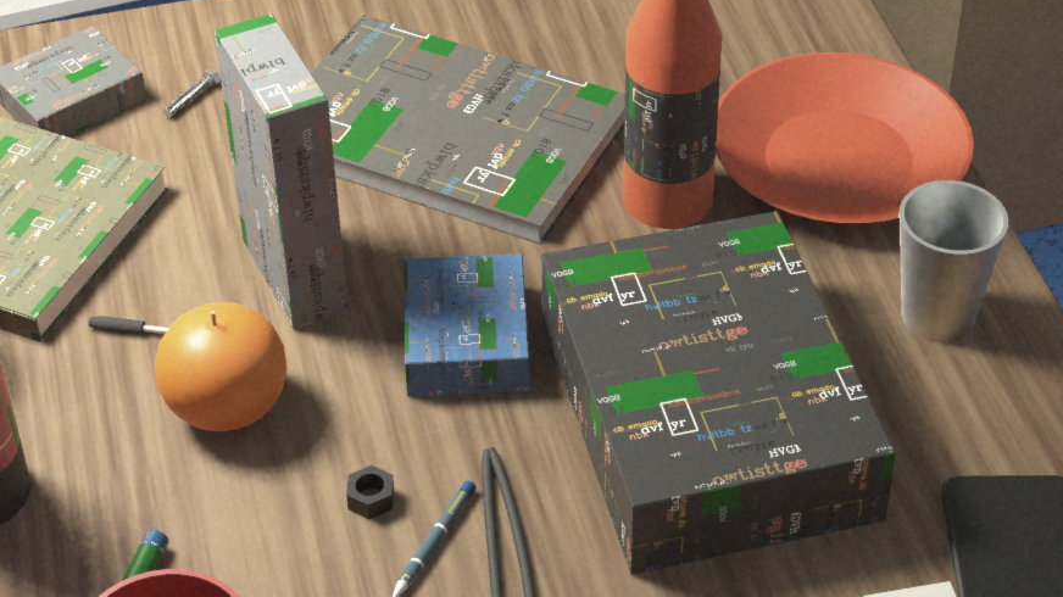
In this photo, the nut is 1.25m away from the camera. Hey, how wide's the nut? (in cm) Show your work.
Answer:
Distance ≈ 125.0 cm (from the question)
Opposite edges: (346, 492), (393, 492)
Size in pixels = 393 - 346 = 47 px
Focal length ≈ 2190 px
Real size = distance × size in pixels / focal length = 125.0 × 47 / 2190 = 2.7 cm
